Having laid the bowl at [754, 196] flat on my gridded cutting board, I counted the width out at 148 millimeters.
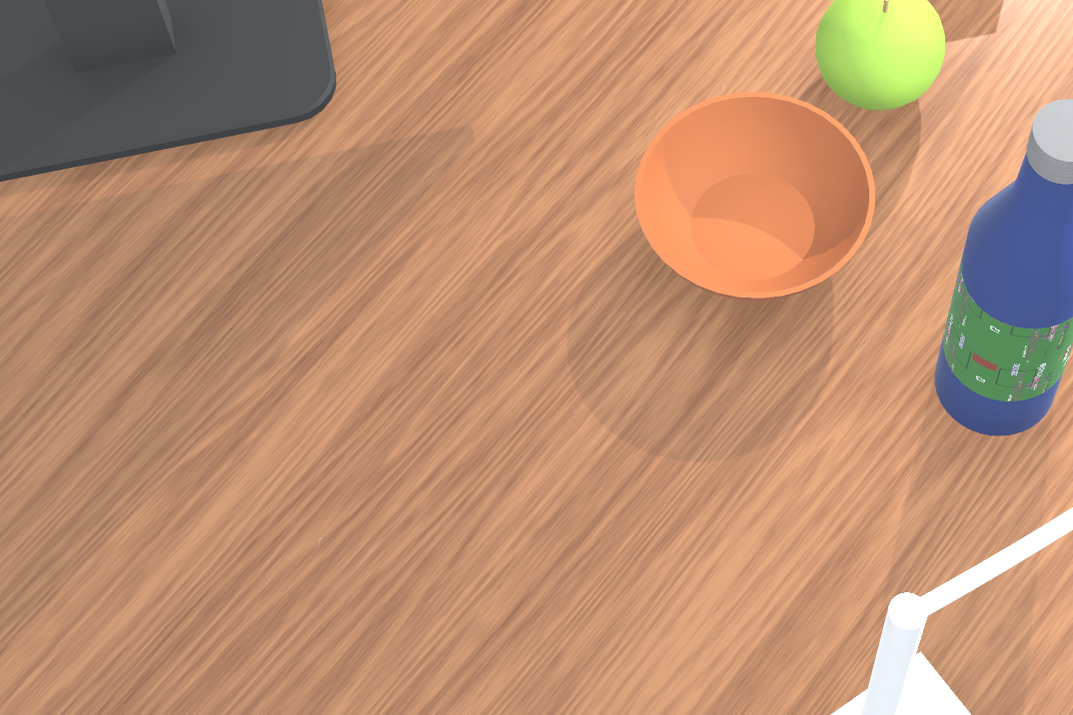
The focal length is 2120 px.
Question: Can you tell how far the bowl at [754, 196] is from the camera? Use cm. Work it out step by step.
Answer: True span = 14.8 cm (your figure)
Opposite edges: (634, 196), (874, 196)
Apparent span = 874 - 634 = 240 px
Depth = focal length * true span / apparent span = 2120 * 14.8 / 240 = 130.7 cm
